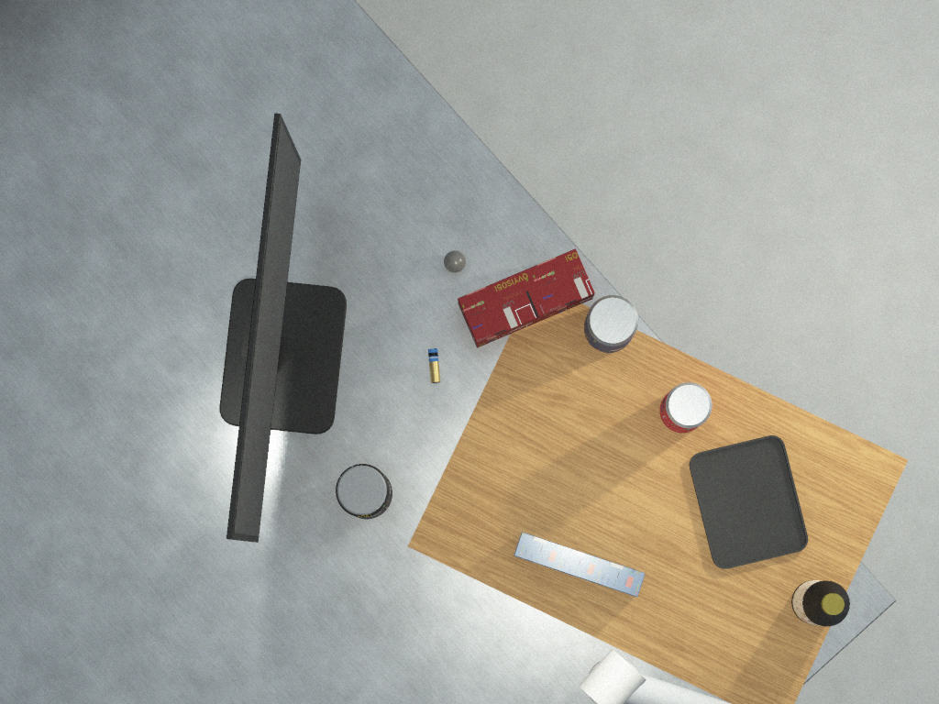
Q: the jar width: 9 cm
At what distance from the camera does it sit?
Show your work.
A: Physical size: about 9.0 cm (your figure)
Edge pixels: (343, 472), (384, 512)
Size in the image = sqrt((384 - 343)^2 + (512 - 472)^2) = 57 px
Focal length: about 2330 px
Depth = focal length * physical size / size in the image = 2330 * 9.0 / 57 = 367.9 cm
